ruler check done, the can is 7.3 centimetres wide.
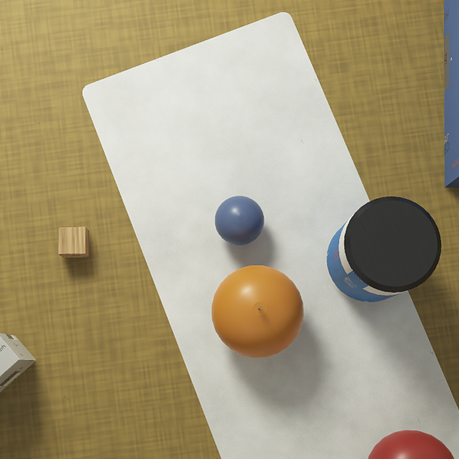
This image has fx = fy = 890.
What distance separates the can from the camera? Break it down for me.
Real size ≈ 7.3 cm (as stated)
Opposite edges: (350, 217), (418, 286)
Apparent size = √((418 − 350)² + (286 − 217)²) = 97 px
Distance from the camera = focal length × real size ÷ apparent size = 890 × 7.3 ÷ 97 = 67.0 cm
